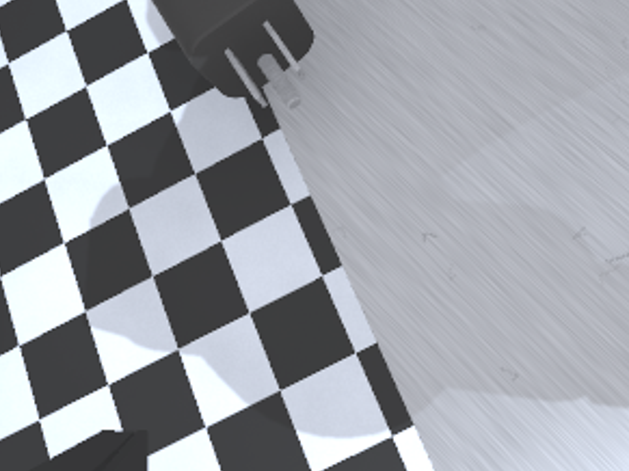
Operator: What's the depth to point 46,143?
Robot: About 229 mm.
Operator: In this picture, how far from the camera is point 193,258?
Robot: About 205 mm.
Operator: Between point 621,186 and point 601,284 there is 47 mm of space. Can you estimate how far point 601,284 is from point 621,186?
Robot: 47 mm.
